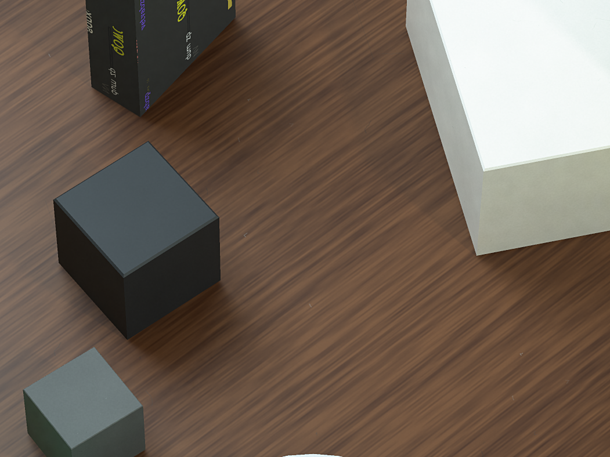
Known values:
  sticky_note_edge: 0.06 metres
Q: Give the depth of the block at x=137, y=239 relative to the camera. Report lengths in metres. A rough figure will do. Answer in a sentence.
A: The distance from the camera to the block at x=137, y=239 is 1.5 metres.
